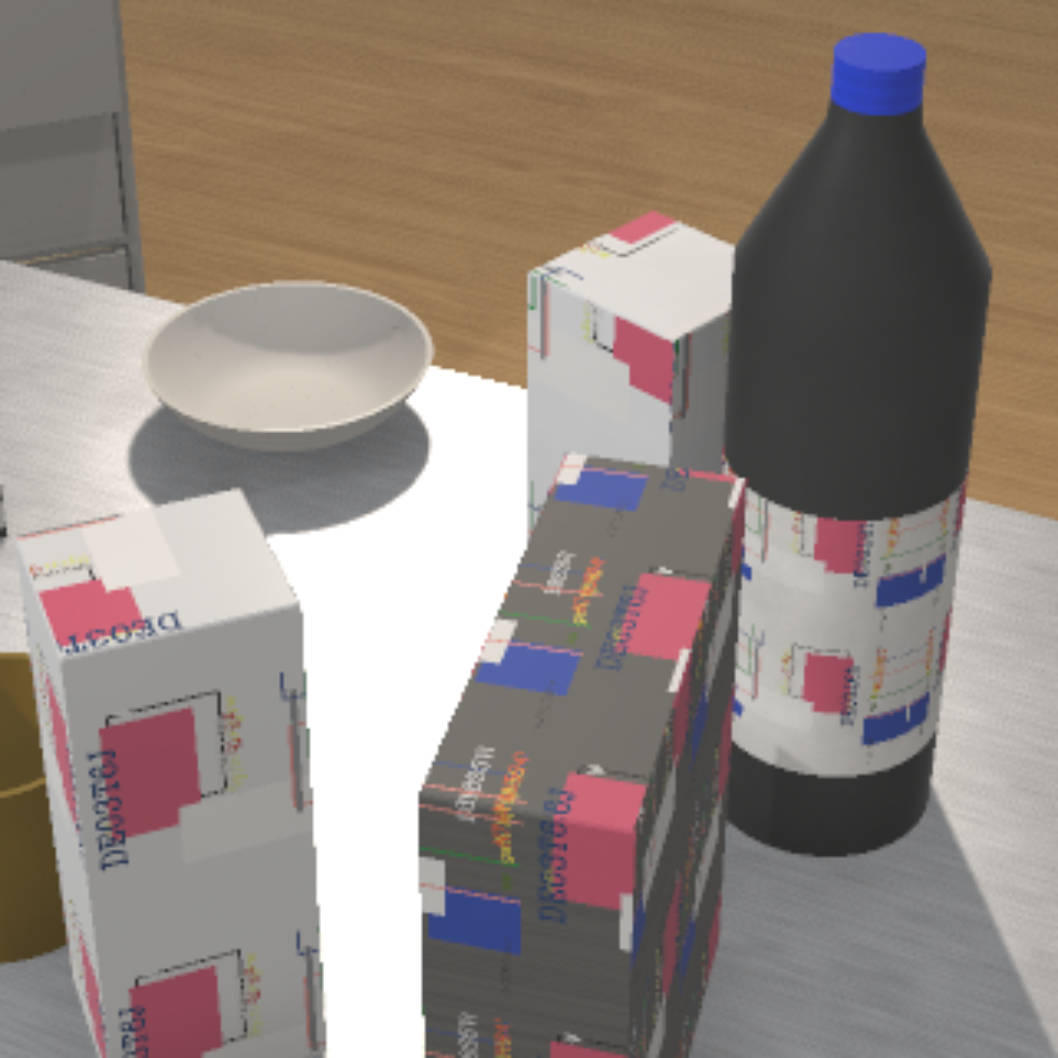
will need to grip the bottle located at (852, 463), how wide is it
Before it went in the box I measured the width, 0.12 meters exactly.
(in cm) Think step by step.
Actual size: about 12.0 cm (as stated)
No estimate is needed, so the answer is 12.0 cm.
